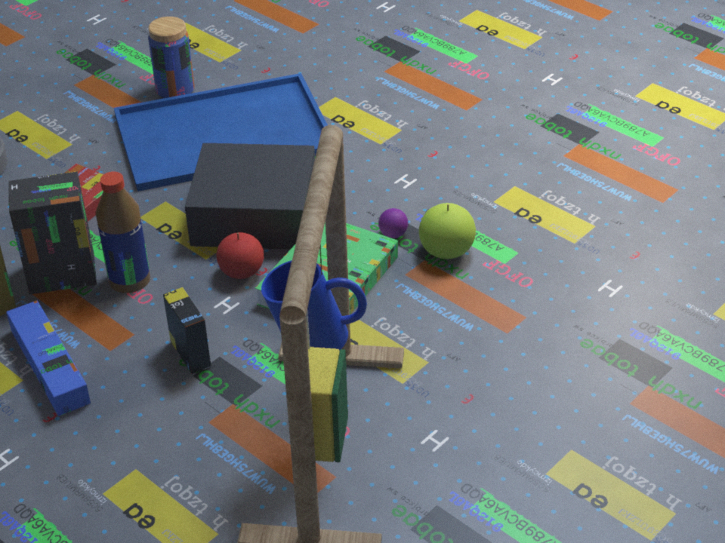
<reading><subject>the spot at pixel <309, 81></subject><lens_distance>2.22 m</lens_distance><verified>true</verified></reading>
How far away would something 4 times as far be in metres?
8.88 m

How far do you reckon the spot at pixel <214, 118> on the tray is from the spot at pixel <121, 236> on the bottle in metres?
0.44 m

